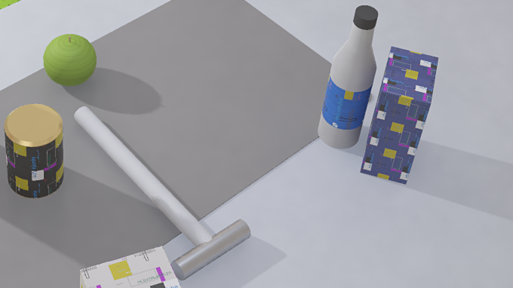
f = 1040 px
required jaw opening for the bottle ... 0.06 meters
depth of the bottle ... 1.4 meters
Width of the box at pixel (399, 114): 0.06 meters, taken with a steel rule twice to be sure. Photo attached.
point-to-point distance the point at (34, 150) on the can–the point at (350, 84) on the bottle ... 0.39 meters
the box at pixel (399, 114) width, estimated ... 0.06 meters
